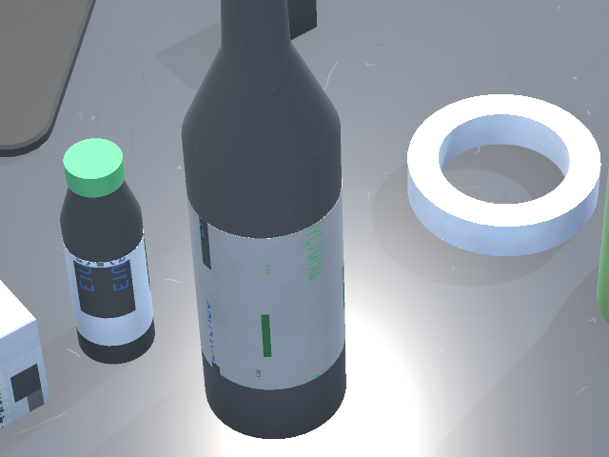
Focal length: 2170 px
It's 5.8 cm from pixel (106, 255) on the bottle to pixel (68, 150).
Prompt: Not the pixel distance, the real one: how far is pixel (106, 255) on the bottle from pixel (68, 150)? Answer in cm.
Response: 5.8

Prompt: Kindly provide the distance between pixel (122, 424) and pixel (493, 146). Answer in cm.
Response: 29.4

